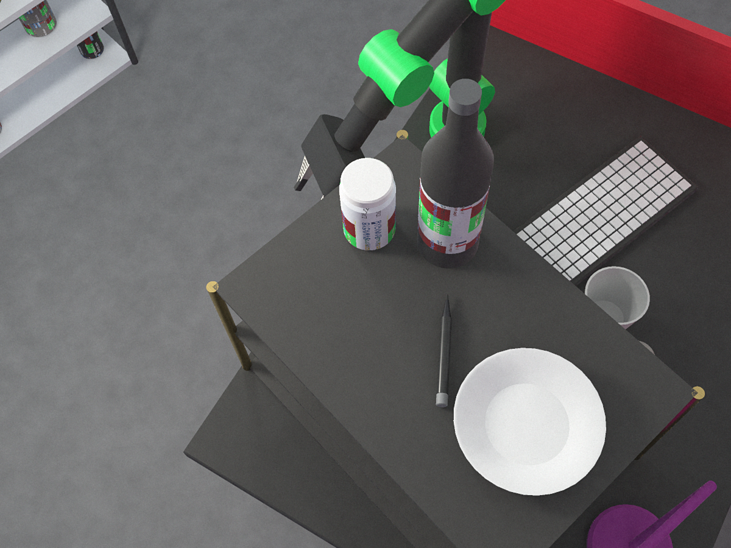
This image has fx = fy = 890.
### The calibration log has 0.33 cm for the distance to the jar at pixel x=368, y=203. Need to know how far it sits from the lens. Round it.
Roughly 99 cm. The 0.33 cm figure must have the wrong number or unit.

